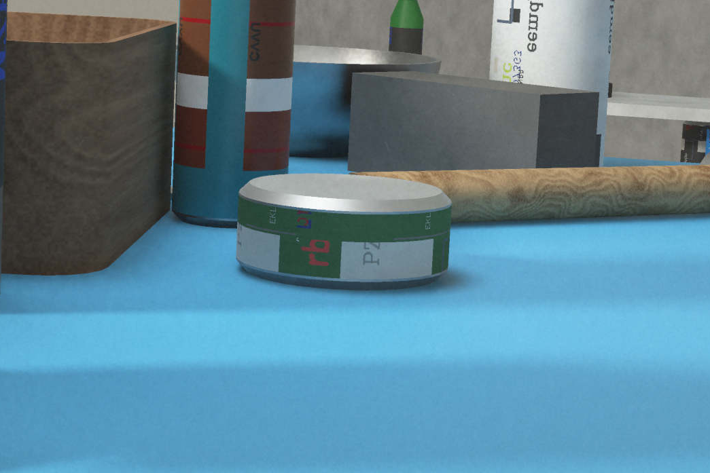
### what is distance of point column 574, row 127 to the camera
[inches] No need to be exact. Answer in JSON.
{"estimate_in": 41}

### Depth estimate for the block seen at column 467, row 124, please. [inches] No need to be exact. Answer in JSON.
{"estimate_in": 42}

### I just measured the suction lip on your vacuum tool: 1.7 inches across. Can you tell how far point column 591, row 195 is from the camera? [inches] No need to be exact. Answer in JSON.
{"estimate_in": 38}

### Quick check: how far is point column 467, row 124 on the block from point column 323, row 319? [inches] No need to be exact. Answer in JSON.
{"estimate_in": 15}

